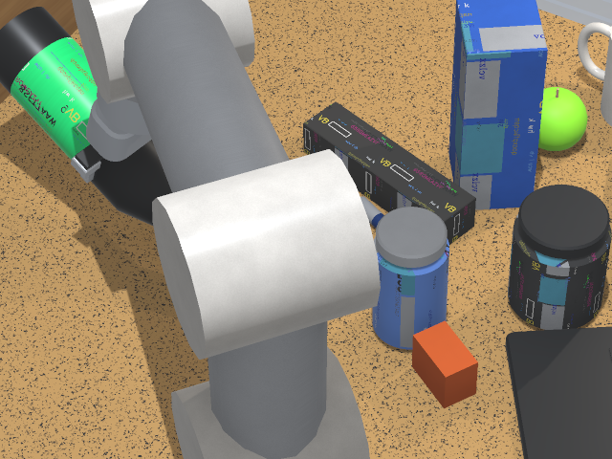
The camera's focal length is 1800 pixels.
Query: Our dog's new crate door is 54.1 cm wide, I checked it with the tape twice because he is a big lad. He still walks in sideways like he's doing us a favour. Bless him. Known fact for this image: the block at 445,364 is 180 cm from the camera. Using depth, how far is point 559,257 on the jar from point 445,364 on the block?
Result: Approx. 15.7 cm
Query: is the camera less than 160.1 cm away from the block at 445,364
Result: No
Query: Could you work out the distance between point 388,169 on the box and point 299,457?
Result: Approx. 54.2 cm
